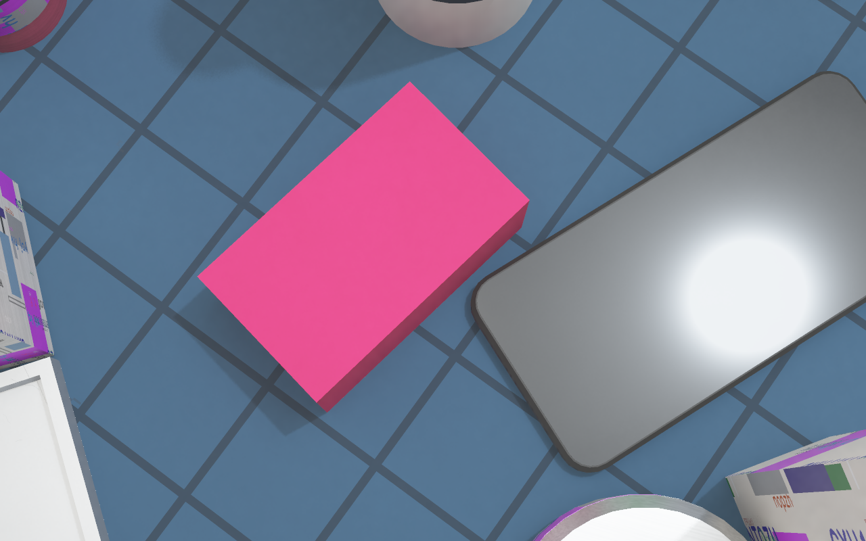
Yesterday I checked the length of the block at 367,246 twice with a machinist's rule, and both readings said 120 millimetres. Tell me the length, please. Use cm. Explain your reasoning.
Real size ≈ 12.0 cm (your figure)
Answer: 12.0 cm
